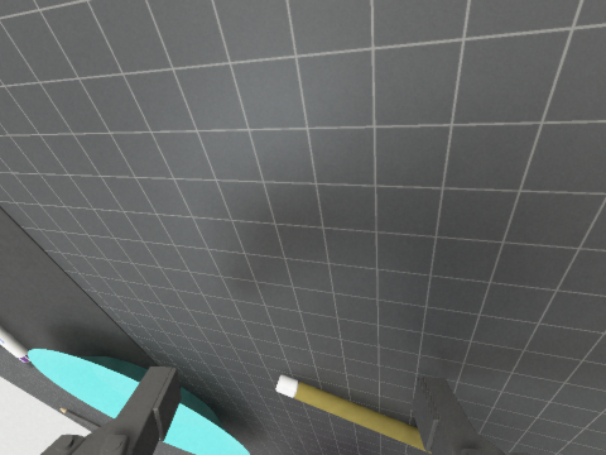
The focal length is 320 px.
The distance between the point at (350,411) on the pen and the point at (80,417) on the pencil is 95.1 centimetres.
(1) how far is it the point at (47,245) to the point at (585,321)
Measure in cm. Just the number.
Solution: 31.8
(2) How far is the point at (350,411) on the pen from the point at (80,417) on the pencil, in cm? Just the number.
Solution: 95.1
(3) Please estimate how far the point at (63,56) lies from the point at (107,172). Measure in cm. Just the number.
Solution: 5.3
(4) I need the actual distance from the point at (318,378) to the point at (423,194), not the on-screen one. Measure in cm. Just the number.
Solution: 18.5
